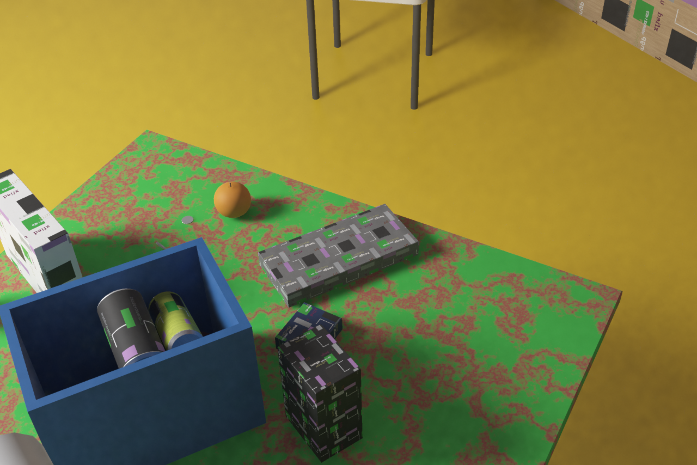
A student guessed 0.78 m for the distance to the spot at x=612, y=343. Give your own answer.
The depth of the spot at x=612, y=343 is 2.49 m.
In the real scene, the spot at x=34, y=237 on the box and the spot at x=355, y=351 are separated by 0.54 m, point to point.
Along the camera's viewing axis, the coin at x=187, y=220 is 1.69 m out.
